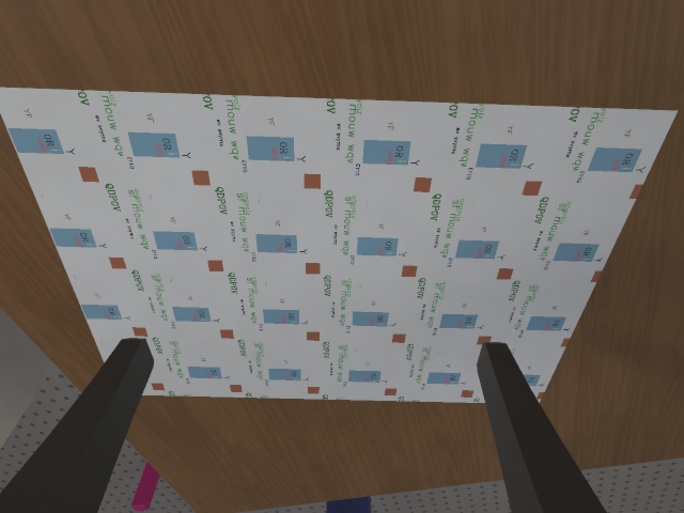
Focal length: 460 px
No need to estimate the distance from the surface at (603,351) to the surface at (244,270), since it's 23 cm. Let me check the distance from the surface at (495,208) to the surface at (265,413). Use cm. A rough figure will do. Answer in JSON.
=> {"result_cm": 22}
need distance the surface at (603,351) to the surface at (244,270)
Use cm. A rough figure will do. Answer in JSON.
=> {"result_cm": 23}
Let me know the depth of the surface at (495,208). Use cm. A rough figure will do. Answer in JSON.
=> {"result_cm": 23}
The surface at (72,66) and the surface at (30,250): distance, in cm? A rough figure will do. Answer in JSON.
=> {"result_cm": 11}
